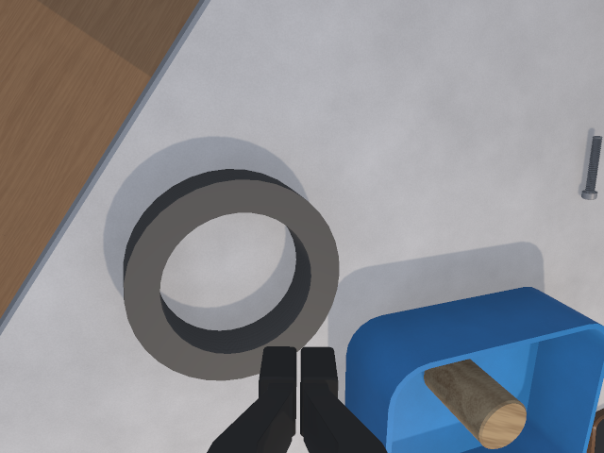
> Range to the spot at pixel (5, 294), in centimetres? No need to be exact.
102 centimetres
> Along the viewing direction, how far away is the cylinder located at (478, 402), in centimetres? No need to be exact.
29 centimetres
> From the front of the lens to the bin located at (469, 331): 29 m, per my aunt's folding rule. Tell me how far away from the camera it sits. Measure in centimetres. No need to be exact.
That 29 m doesn't fit this picture. I'd estimate 29 centimetres.
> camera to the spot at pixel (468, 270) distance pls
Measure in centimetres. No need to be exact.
32 centimetres
